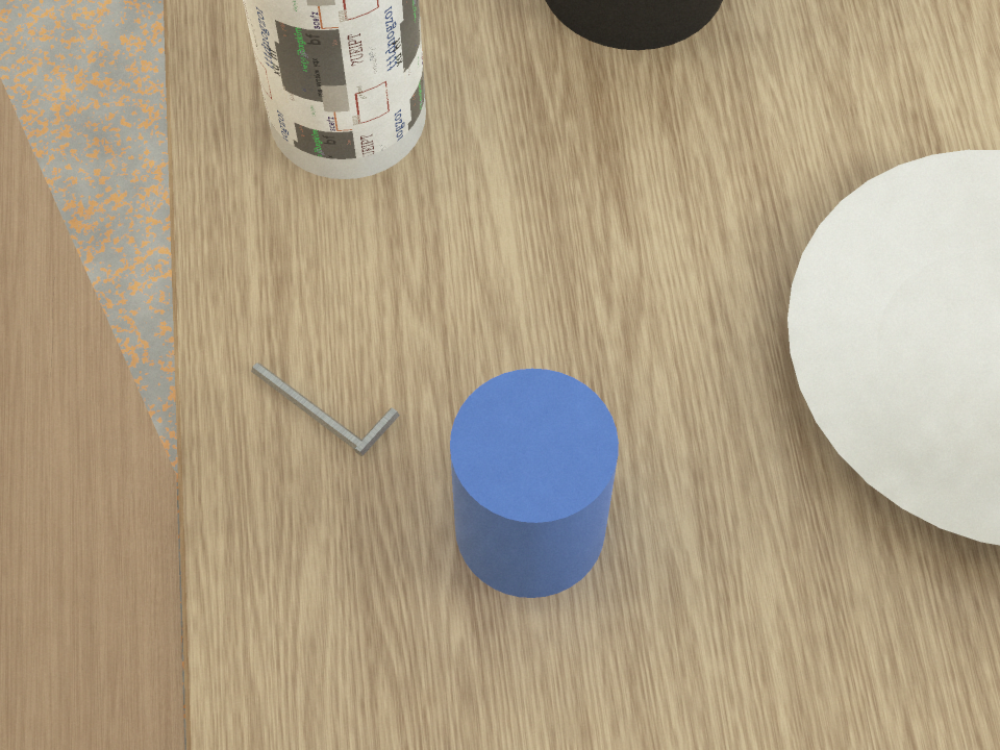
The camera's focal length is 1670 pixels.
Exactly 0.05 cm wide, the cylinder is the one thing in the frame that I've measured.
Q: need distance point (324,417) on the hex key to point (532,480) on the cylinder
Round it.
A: 0.12m
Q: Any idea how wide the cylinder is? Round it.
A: That 0.05 cm doesn't fit this picture. I'd estimate 0.05m.
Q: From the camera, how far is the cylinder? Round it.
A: 0.55m
